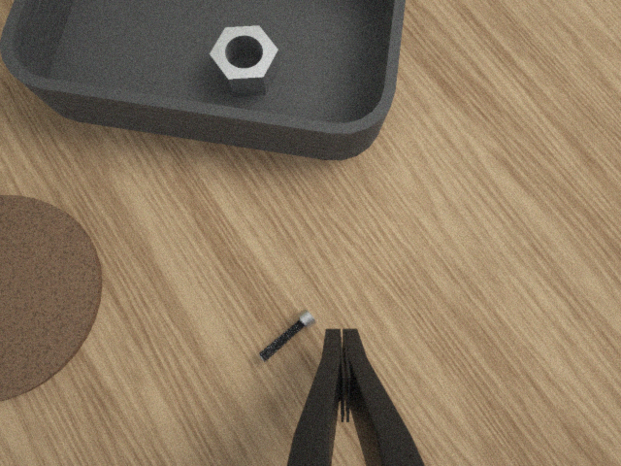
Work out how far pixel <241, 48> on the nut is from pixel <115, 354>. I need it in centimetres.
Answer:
~17.8 cm
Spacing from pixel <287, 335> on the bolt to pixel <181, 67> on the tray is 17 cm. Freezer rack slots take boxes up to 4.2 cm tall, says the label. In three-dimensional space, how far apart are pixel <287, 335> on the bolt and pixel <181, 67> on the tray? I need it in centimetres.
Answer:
17 cm
